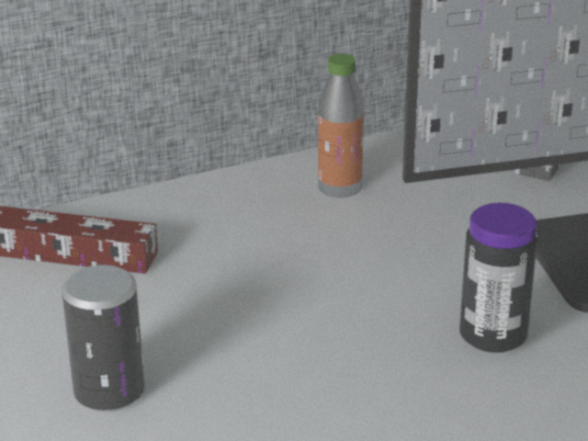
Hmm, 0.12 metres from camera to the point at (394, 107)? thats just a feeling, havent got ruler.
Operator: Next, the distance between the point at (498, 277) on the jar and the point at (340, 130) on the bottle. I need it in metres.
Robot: 0.33 metres
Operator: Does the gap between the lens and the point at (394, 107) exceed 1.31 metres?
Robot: Yes
